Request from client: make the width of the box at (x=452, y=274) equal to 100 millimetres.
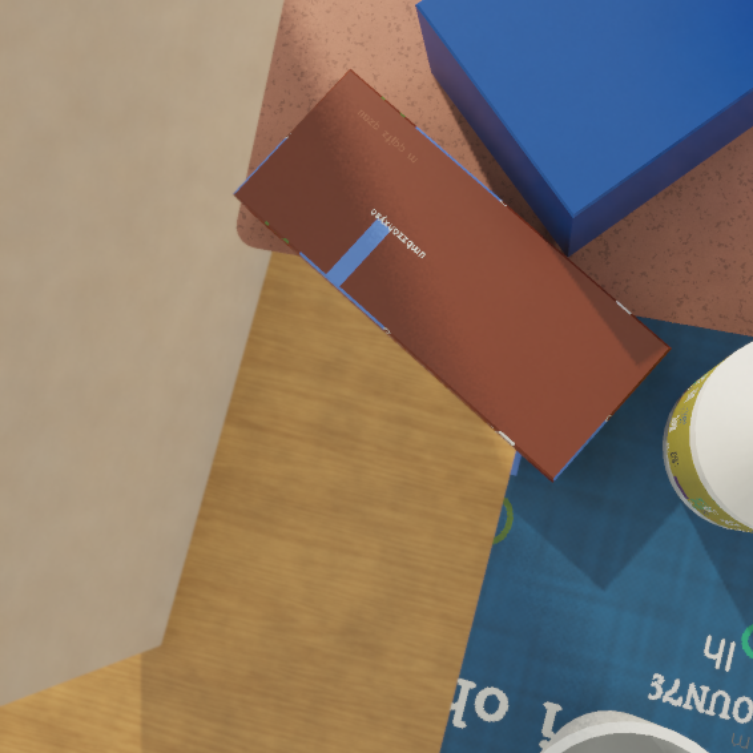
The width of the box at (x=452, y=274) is 59 millimetres.
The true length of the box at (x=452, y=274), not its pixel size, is 144 millimetres.
